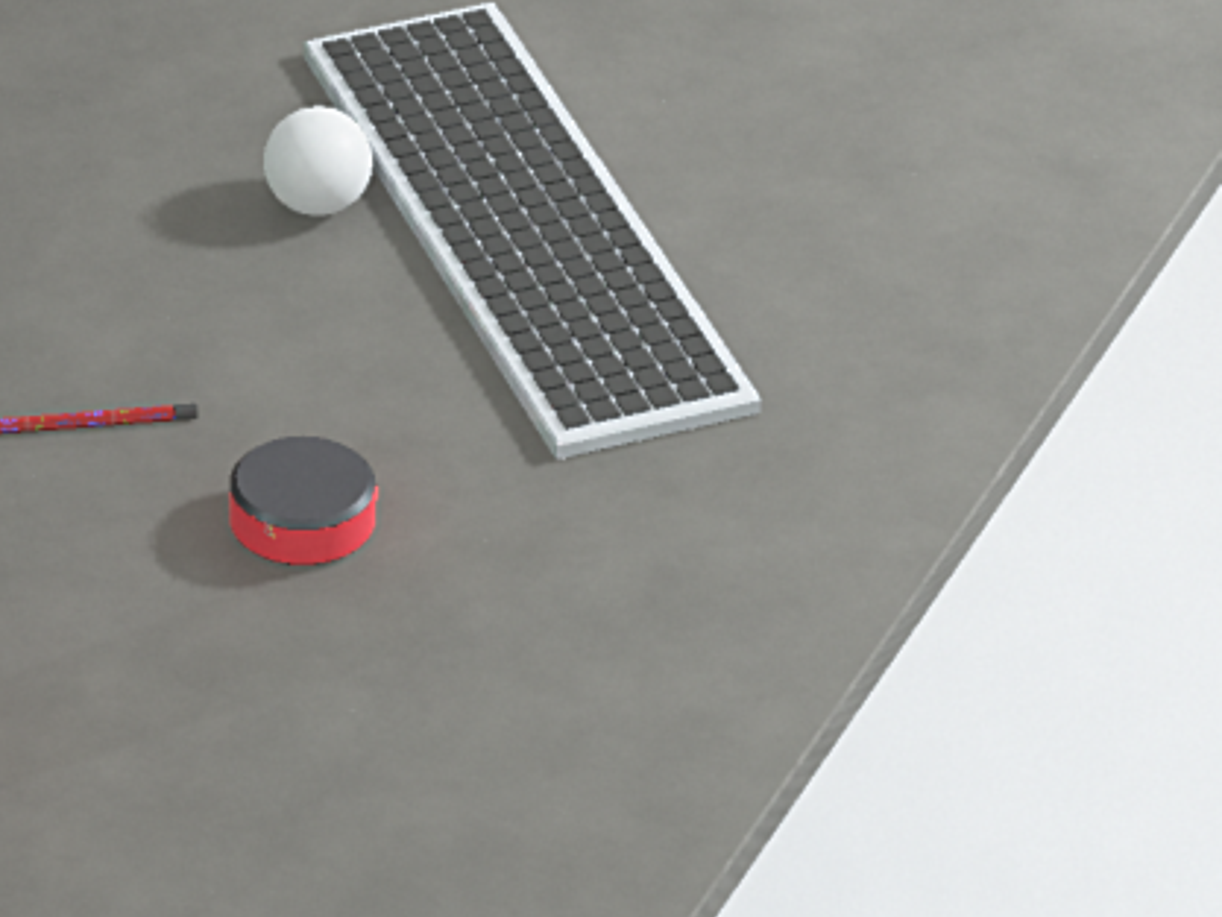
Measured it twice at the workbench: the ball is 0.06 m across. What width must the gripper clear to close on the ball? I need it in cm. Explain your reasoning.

Real size = 6.0 cm (your figure)
No estimate is needed, so the answer is 6.0 cm.
